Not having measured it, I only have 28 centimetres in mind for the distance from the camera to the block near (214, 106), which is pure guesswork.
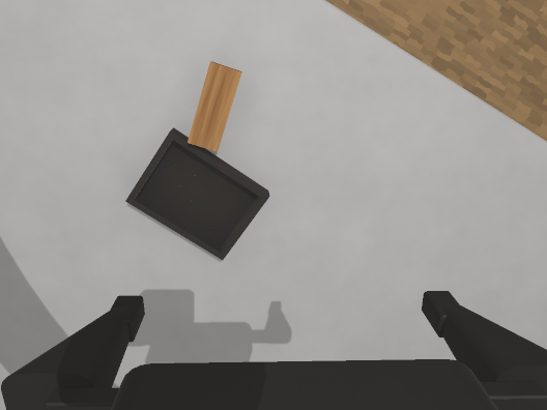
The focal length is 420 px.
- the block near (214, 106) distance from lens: 39.2 centimetres
